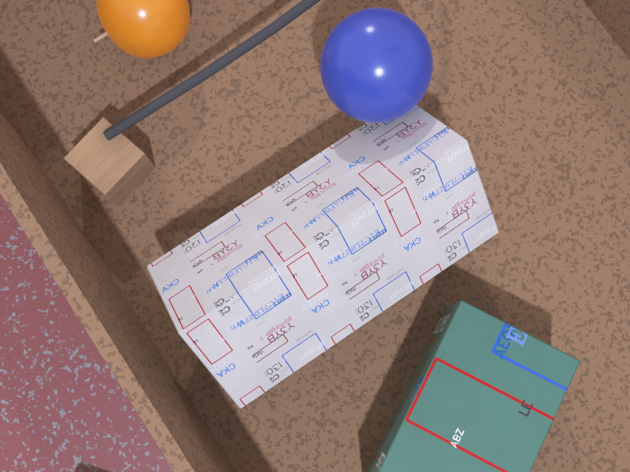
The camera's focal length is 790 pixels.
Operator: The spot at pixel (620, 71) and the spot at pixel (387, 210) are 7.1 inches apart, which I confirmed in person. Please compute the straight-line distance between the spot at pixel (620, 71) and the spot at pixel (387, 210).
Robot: 7.1 inches
